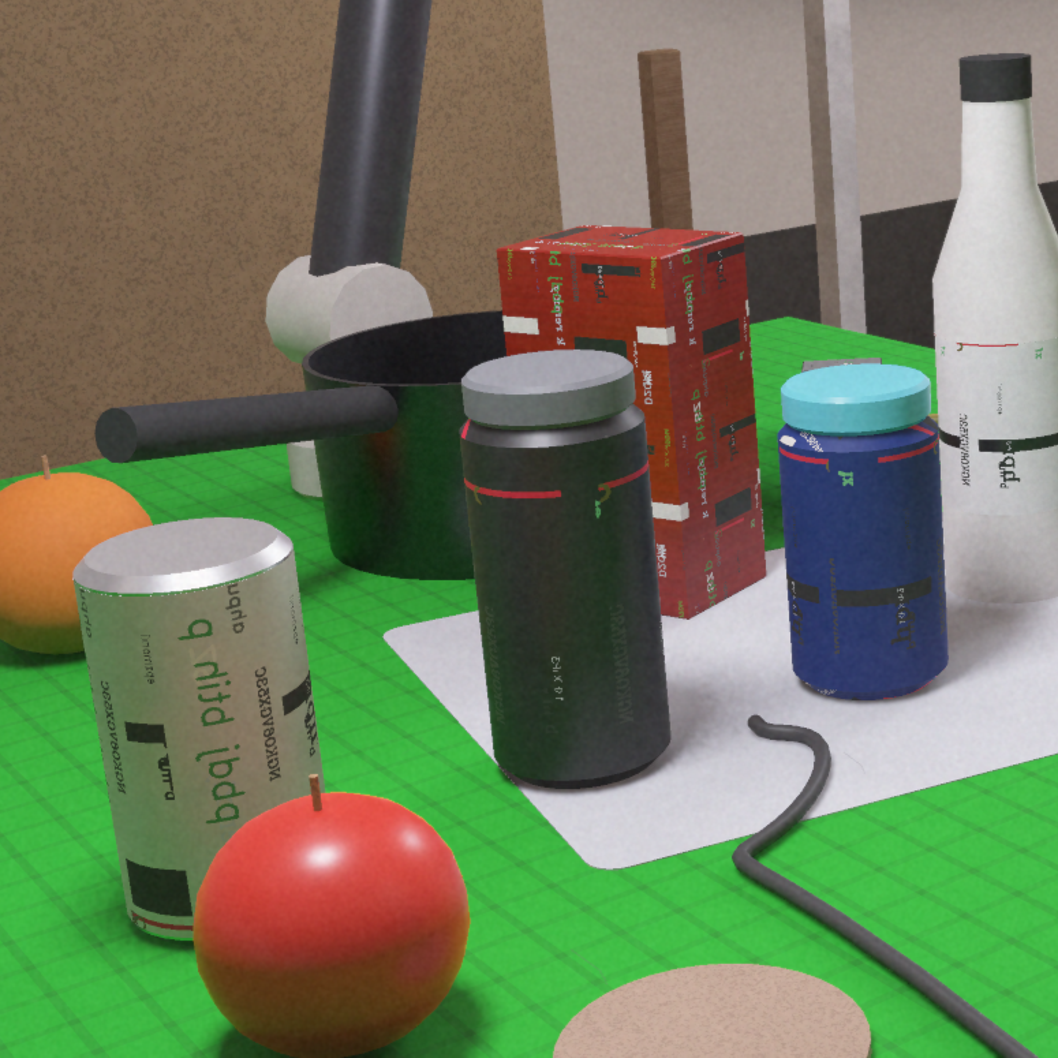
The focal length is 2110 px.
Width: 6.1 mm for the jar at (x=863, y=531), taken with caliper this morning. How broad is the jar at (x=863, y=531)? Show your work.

6.1 mm can't be right, so I'll go by the picture.
Distance ≈ 81.0 cm
Edges: (784, 535), (942, 528)
Size in pixels = √((942 - 784)² + (535 - 528)²) = 158 px
Real size = distance × size in pixels / focal length = 81.0 × 158 / 2110 = 6.1 cm
